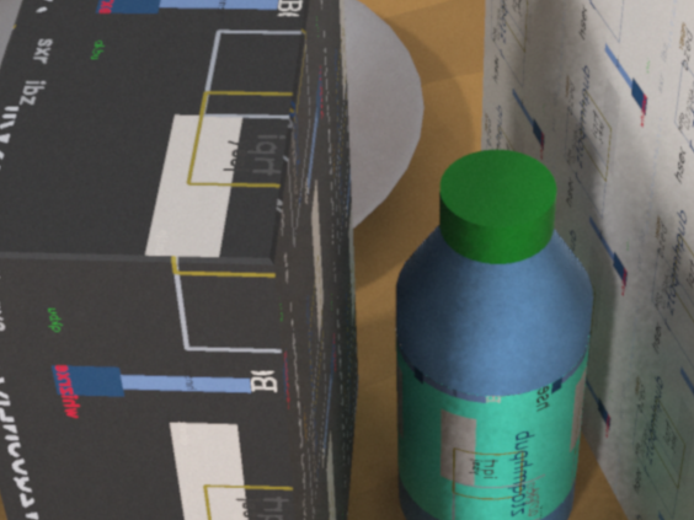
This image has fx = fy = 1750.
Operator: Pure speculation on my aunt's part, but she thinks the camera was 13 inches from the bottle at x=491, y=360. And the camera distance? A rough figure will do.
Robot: 18 inches
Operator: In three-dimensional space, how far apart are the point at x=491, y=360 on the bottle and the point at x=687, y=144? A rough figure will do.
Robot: 3 inches
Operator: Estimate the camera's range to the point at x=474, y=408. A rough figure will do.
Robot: 18 inches
